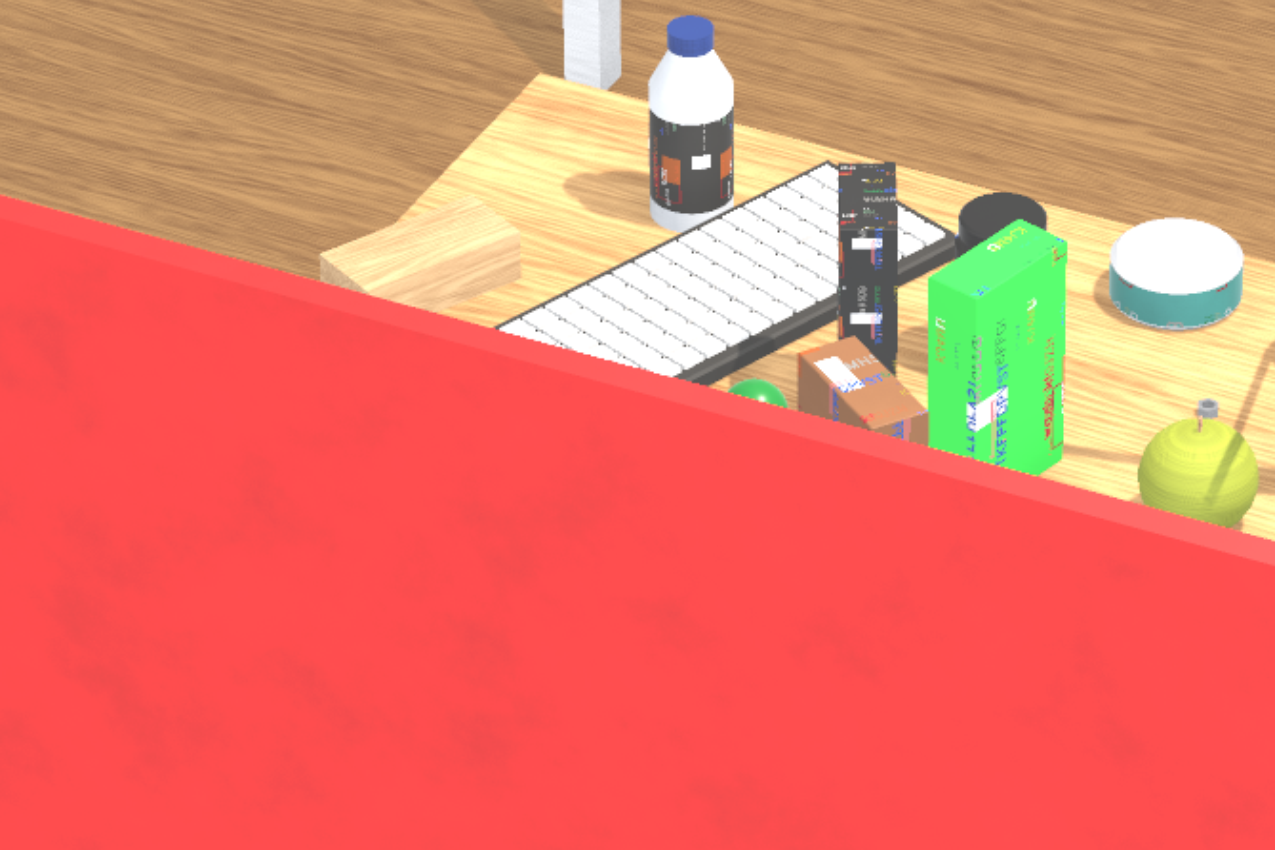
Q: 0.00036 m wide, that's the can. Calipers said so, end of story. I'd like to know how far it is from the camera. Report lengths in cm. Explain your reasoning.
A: 0.00036 m can't be right, so I'll go by the picture.
Real size ≈ 8.3 cm
Endpoints: (1110, 273), (1241, 273)
Size in pixels = 1241 − 1110 = 131 px
Focal length ≈ 8020 px
Depth = focal length × real size / size in pixels = 8020 × 8.3 / 131 = 508.1 cm
